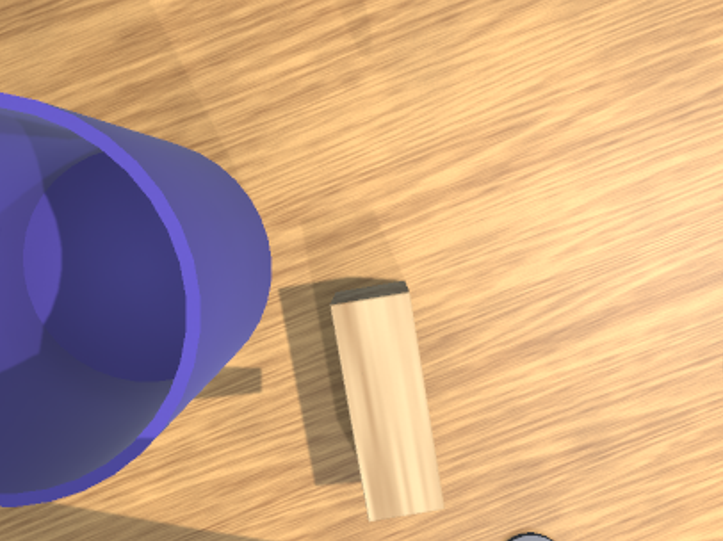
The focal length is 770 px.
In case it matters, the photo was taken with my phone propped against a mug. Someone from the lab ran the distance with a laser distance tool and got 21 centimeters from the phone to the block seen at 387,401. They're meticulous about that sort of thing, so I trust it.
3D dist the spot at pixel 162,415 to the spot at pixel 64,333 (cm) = 10.9
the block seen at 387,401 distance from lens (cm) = 21
